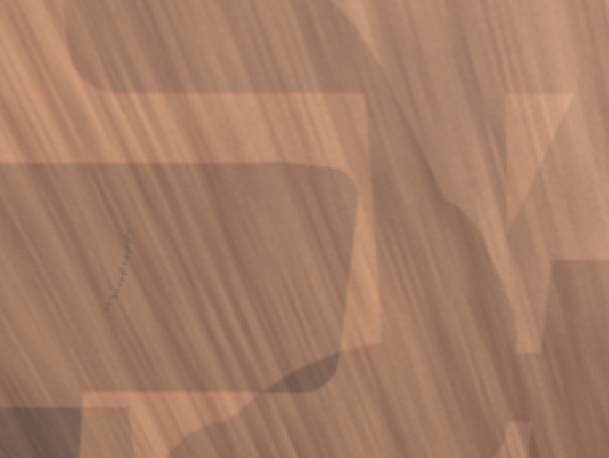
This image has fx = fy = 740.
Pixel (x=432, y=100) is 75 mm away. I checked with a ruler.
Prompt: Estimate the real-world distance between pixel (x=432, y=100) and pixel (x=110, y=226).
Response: 36 mm

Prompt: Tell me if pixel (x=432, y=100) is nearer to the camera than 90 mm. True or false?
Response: true

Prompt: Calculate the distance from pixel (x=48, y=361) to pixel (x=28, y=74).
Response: 32 mm

